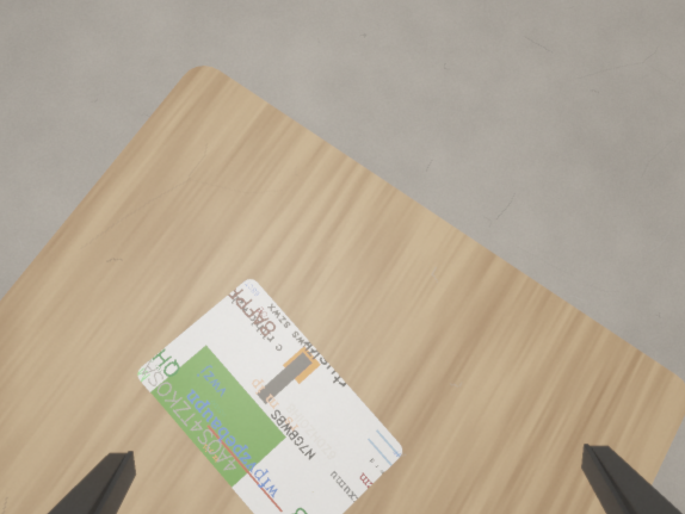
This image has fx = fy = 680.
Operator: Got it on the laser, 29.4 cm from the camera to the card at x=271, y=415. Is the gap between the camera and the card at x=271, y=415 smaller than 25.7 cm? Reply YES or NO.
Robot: NO
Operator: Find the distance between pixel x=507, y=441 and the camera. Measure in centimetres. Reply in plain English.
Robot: The camera sees pixel x=507, y=441 at a depth of 30.6 cm.
